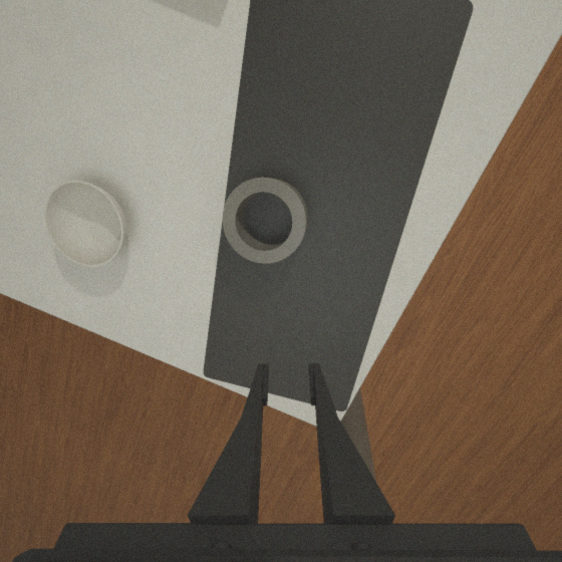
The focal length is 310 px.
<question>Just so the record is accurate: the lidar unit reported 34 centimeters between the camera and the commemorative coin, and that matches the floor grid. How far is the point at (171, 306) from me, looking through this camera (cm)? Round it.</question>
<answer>It's 51 centimeters away.</answer>
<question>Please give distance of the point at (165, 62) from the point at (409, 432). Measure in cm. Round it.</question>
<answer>Looks like 147 centimeters.</answer>
